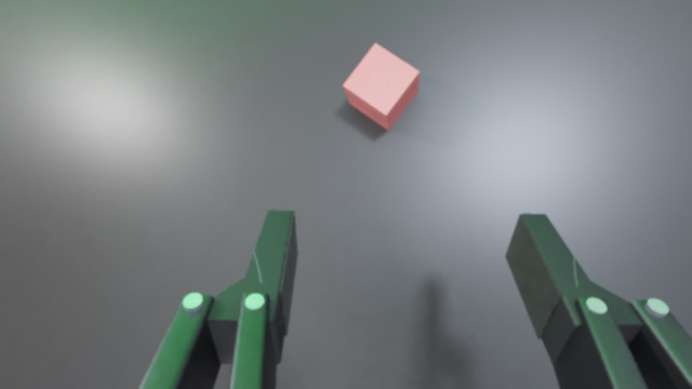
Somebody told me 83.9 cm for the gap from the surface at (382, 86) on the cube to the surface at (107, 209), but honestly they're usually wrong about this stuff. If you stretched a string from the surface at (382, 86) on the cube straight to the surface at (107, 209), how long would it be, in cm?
About 18.6 cm

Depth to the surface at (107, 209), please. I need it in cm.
About 26.8 cm

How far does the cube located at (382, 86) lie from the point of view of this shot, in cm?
About 22.2 cm

